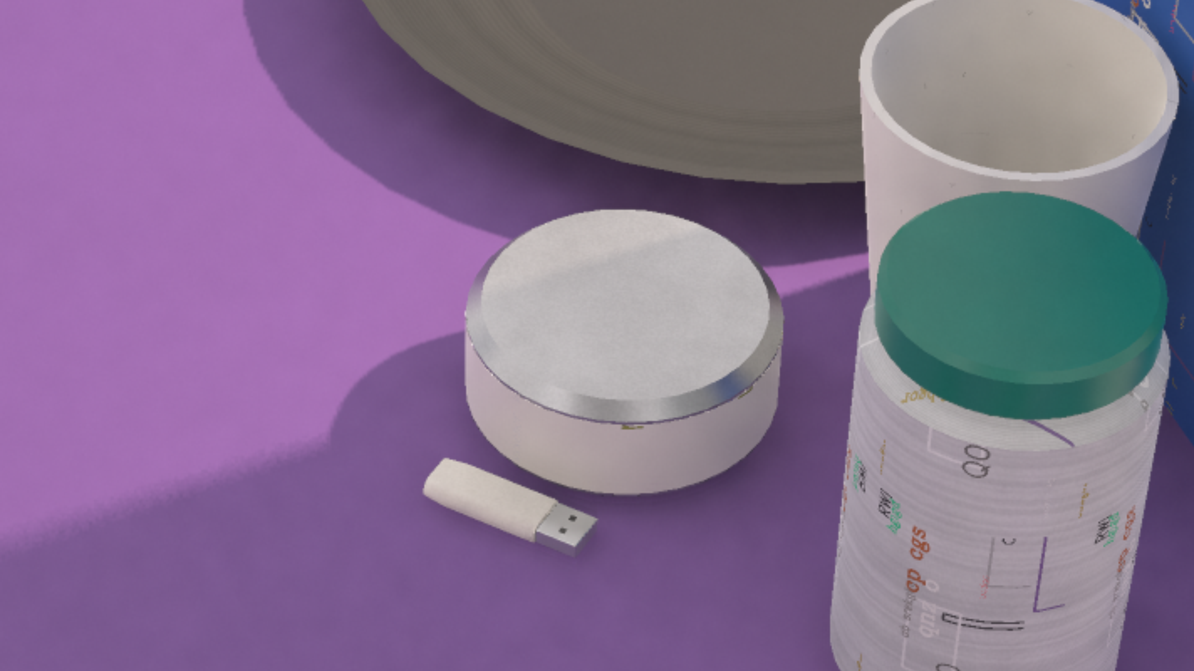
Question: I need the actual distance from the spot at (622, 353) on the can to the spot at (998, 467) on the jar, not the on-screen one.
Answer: Approximately 15.3 cm

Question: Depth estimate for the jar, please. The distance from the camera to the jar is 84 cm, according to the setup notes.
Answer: 84 cm

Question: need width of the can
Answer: Approximately 8.3 cm

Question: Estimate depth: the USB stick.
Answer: Approximately 95.4 cm

